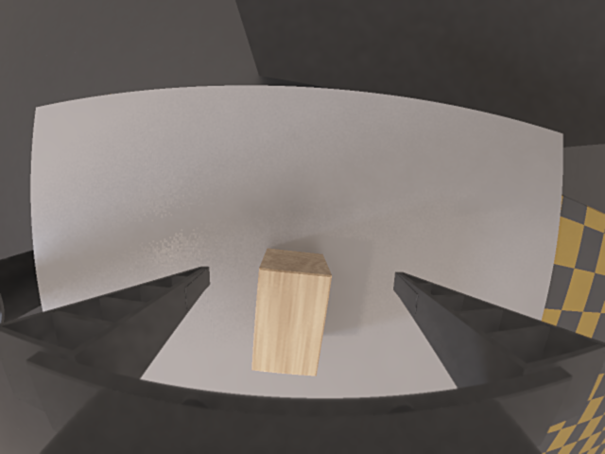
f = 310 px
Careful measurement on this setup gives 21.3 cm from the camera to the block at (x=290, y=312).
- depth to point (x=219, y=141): 26.3 cm
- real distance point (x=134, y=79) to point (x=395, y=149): 127.8 cm
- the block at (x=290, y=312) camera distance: 21.3 cm
